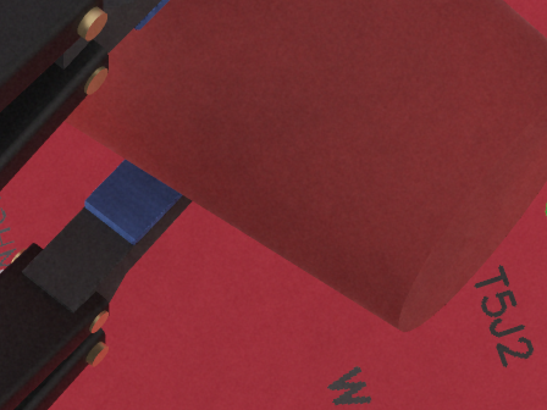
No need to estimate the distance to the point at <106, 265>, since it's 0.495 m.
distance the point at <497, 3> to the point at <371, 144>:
0.04 m
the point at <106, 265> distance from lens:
0.495 m
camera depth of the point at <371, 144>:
0.432 m
